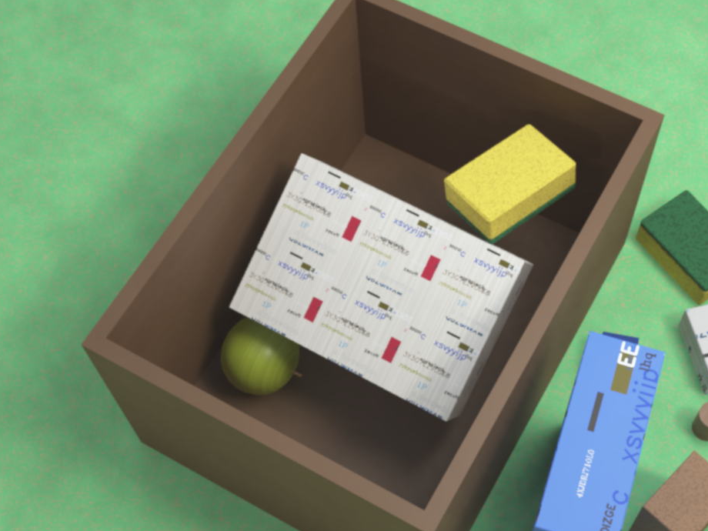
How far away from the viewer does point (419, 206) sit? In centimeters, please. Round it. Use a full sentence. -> The camera sees point (419, 206) at a depth of 121 cm.
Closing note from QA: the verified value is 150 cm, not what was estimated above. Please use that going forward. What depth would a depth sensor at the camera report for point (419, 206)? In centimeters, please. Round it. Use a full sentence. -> The scene depth at point (419, 206) is 150 cm.
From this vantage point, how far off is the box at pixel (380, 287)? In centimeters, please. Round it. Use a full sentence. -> Seen from the camera, the box at pixel (380, 287) lies at a depth of 126 cm.
